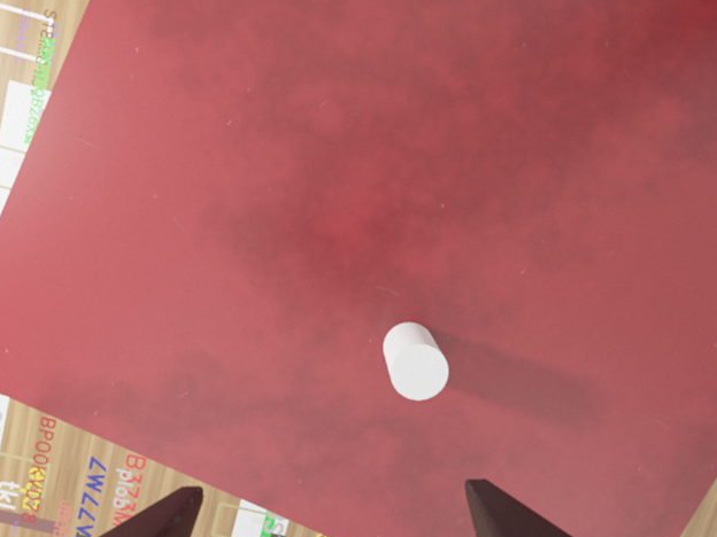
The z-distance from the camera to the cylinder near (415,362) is 11 in.
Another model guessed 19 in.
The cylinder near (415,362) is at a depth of 11 in.
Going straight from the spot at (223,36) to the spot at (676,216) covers 10 in.
